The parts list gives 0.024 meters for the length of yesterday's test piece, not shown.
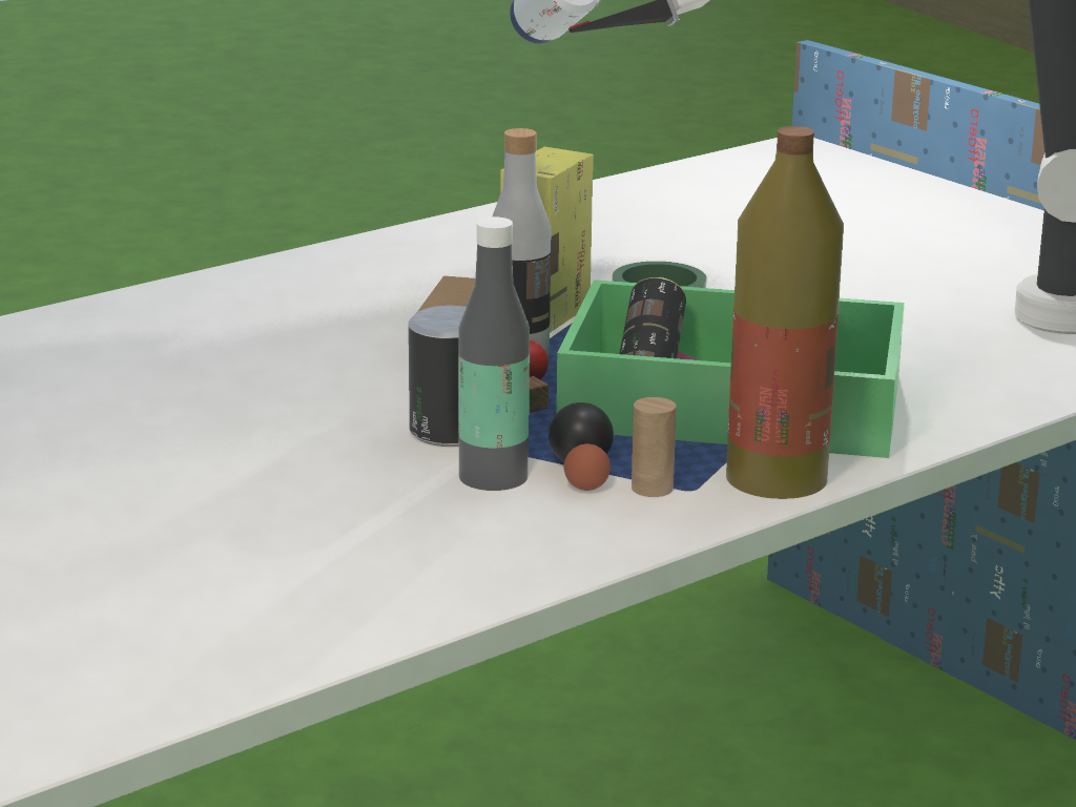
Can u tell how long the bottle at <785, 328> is approx. 0.32 meters
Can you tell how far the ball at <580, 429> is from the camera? approx. 1.99 meters
